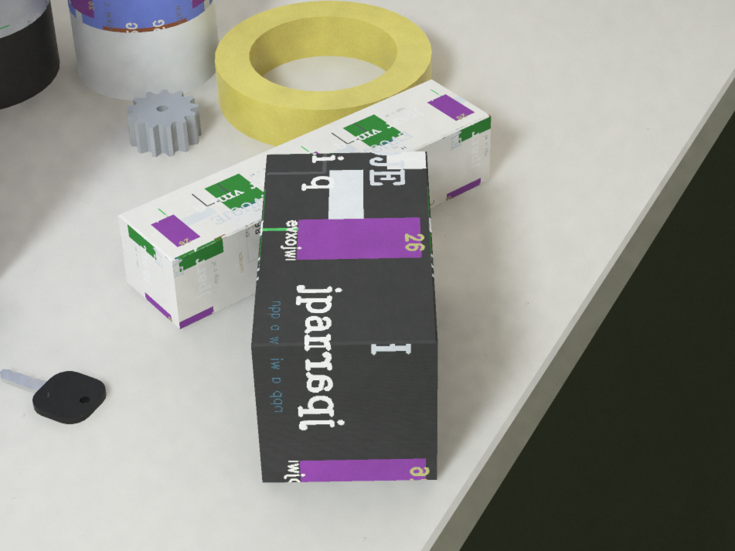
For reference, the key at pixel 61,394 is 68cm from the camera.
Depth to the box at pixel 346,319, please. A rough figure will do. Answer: 61cm
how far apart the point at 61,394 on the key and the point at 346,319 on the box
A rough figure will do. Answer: 14cm
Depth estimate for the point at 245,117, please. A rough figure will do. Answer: 83cm
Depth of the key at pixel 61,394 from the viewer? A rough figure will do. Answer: 68cm
